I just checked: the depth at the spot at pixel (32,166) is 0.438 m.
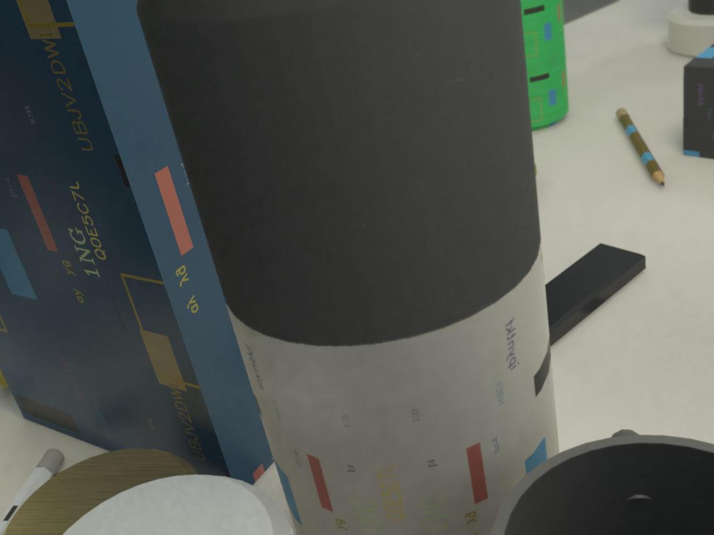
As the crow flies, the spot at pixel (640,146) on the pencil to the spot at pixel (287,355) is 0.625 m.
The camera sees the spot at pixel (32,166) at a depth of 0.438 m.
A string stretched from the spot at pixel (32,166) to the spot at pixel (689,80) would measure 0.576 m.
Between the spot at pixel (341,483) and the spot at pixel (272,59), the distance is 0.151 m.
